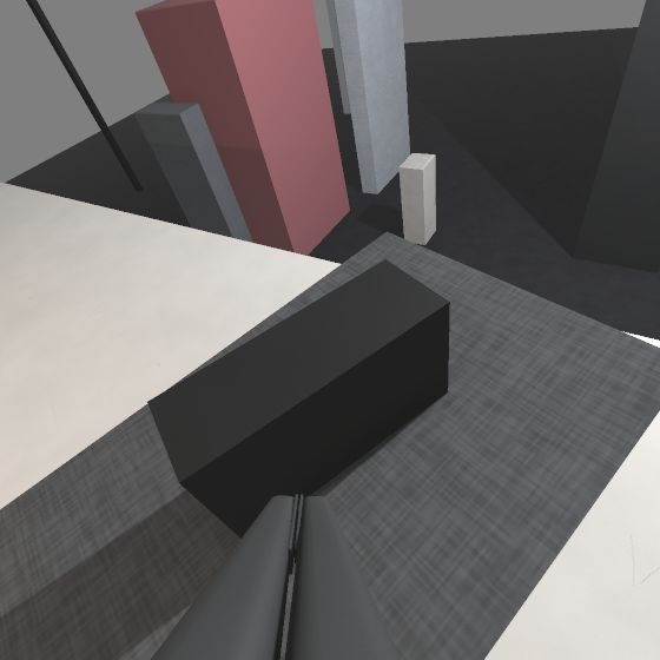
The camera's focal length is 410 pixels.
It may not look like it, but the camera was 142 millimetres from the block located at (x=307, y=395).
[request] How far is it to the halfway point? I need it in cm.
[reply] That would be 7.1 cm.
